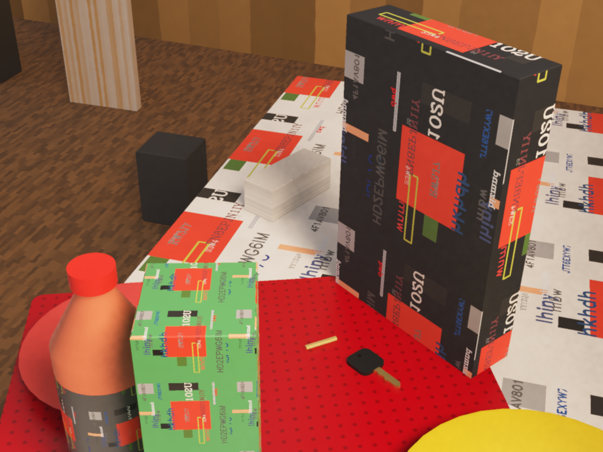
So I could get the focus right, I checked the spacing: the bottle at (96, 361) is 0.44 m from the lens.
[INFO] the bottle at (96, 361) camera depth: 0.44 m
